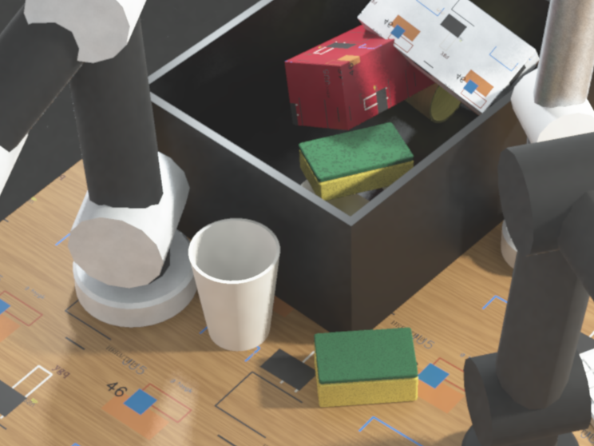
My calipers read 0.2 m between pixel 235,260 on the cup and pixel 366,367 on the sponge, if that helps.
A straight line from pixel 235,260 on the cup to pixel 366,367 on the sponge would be 0.2 m long.
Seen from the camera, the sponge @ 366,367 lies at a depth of 2.1 m.
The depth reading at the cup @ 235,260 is 2.2 m.
